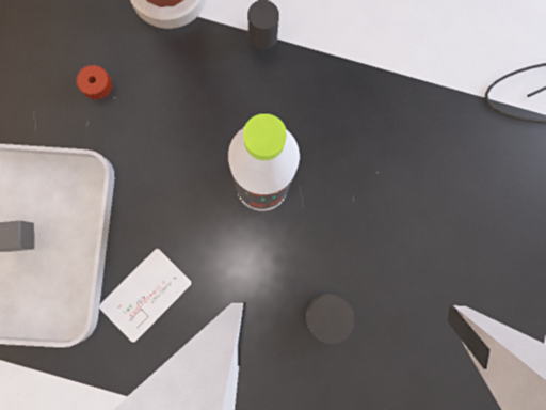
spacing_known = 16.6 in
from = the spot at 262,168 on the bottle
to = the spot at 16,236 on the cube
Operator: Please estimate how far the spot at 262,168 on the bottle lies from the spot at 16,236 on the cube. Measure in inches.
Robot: I get 16.6 in.
